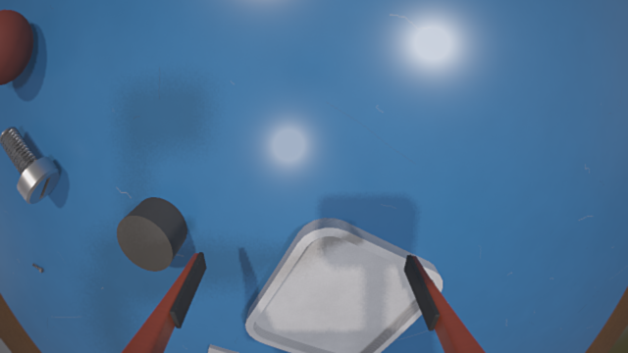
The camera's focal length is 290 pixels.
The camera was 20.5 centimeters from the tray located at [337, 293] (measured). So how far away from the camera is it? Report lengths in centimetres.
20.5 centimeters

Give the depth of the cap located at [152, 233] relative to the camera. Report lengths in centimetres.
15.7 centimeters

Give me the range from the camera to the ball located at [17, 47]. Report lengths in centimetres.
10.7 centimeters

